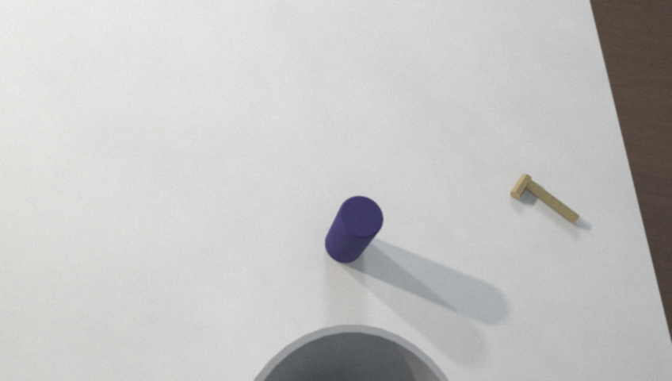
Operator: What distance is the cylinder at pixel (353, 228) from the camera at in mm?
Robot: 254
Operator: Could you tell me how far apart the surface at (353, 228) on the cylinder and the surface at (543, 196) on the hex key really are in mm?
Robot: 171
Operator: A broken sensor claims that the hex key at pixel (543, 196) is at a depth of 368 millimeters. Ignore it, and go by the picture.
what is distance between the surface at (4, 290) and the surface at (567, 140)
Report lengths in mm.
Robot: 407
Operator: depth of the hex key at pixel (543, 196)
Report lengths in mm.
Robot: 343
